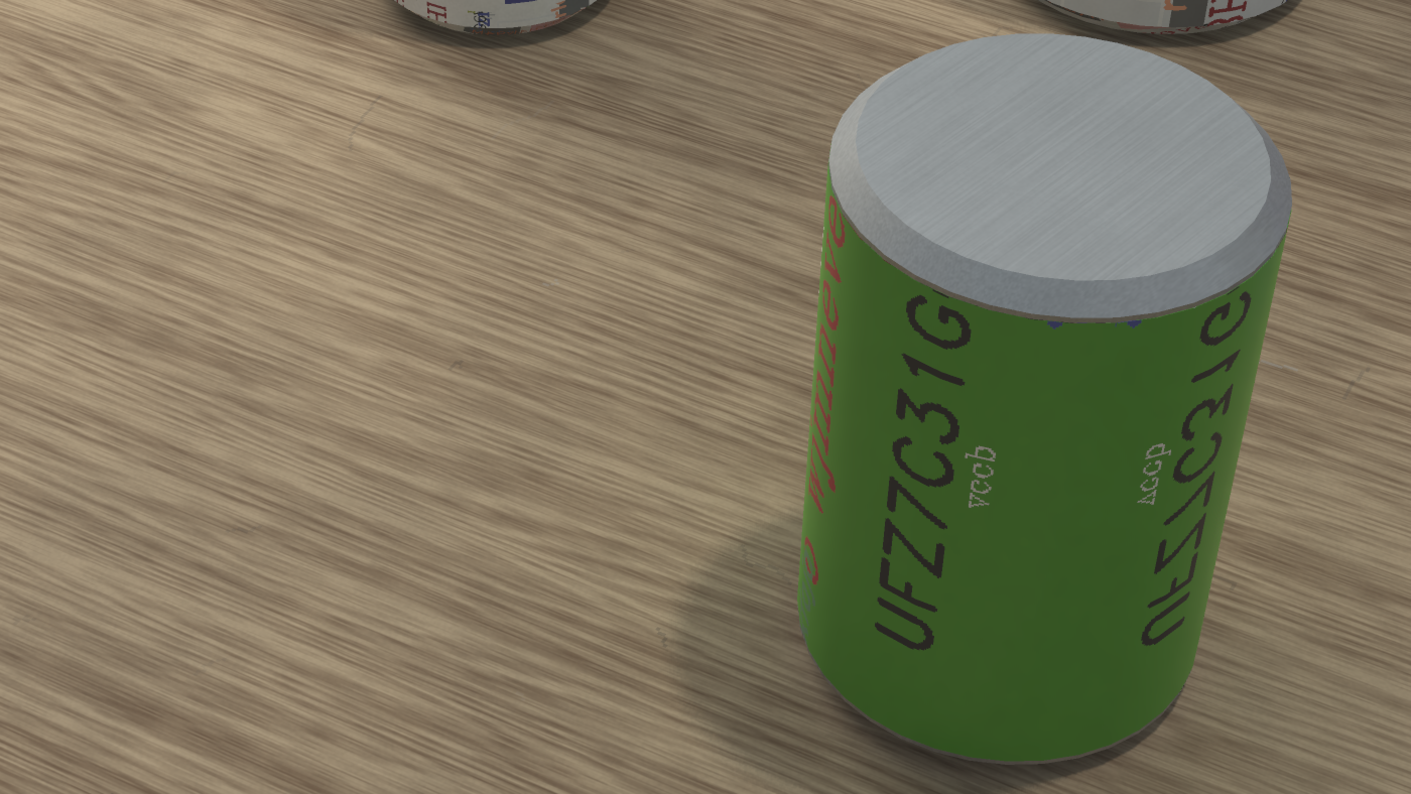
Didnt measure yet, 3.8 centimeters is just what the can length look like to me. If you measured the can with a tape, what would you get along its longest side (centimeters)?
12.6 centimeters
